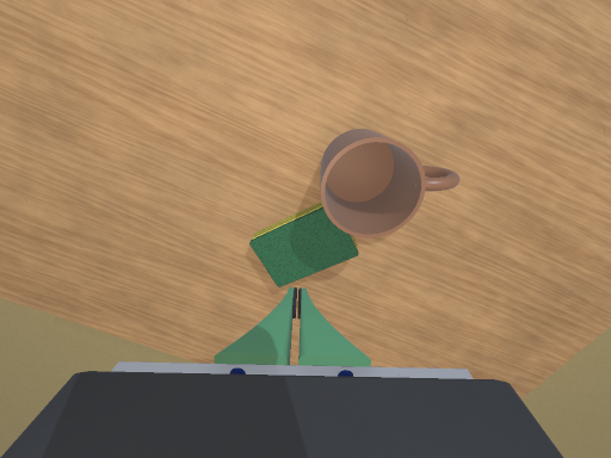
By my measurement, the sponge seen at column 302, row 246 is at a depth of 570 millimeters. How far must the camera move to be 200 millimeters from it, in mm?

370 millimeters.

